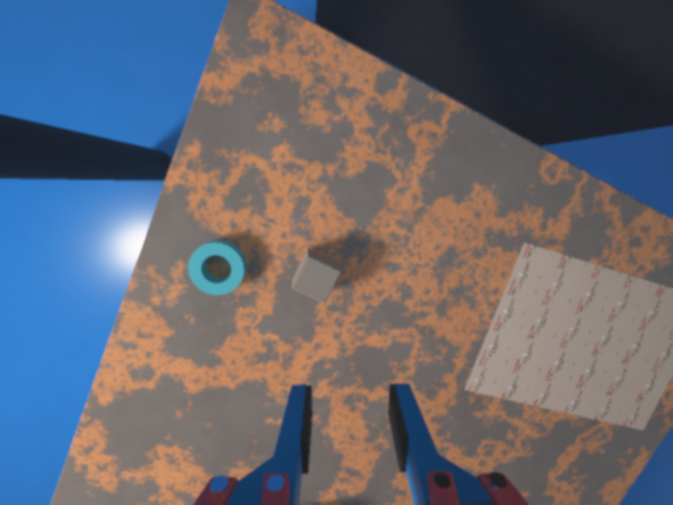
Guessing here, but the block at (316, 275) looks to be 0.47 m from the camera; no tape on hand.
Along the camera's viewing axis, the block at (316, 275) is 0.35 m out.
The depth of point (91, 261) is 1.01 m.
